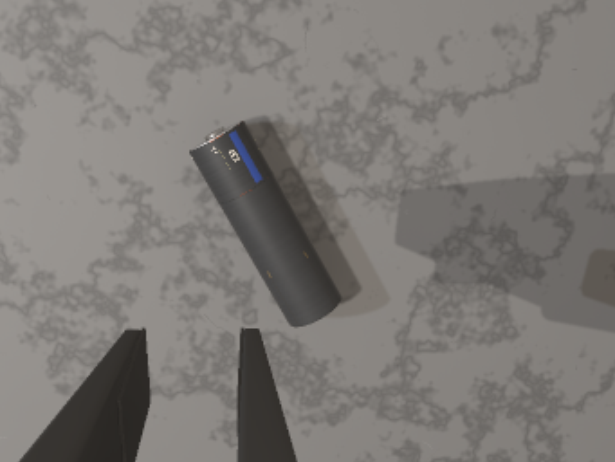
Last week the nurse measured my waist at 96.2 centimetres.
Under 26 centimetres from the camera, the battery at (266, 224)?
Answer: Yes
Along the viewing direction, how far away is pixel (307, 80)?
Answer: About 22.2 centimetres.
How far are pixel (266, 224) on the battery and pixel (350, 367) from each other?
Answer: About 7.1 centimetres.
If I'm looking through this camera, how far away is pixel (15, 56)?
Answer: I'd say 21 centimetres.
